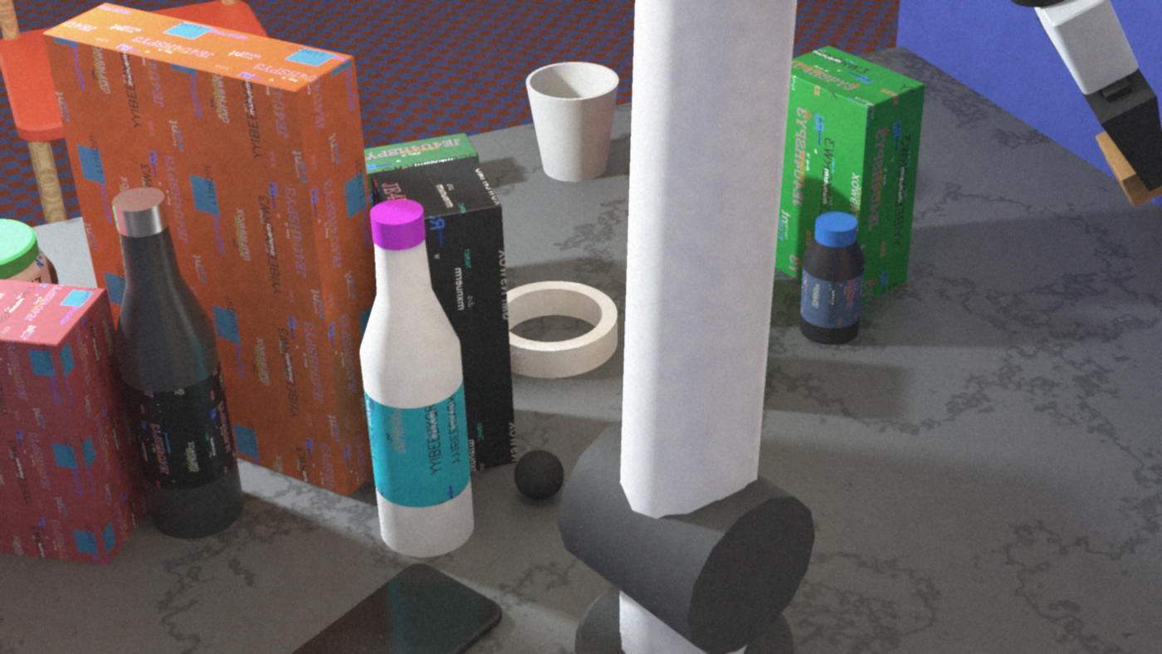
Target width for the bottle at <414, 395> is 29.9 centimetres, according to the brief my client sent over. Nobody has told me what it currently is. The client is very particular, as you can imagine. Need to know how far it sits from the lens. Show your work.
True size ≈ 5.9 cm
Edge pixels: (363, 382), (462, 374)
Size in pixels = sqrt((462 - 363)^2 + (382 - 374)^2) = 99 px
Focal length ≈ 1630 px
Depth = focal length * true size / size in pixels = 1630 * 5.9 / 99 = 97.1 cm
